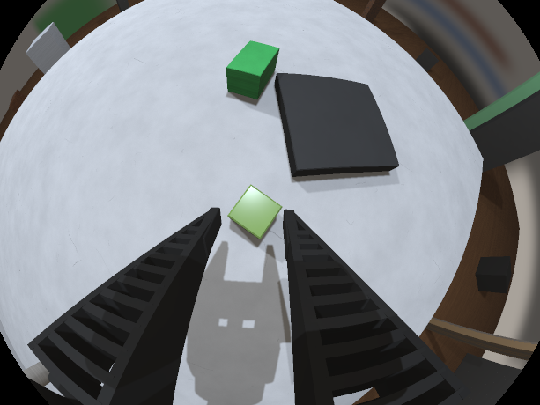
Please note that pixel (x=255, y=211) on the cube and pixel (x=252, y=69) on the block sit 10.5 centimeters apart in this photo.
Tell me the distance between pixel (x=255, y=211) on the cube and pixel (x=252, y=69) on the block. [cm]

10.5 centimeters

